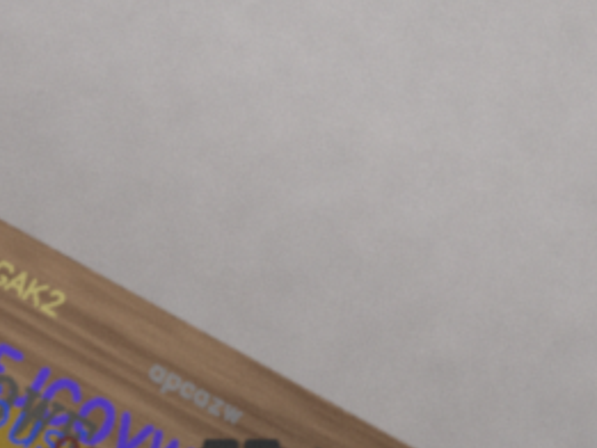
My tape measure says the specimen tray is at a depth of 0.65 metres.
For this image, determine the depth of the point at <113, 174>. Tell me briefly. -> Somewhere near 1.25 metres.
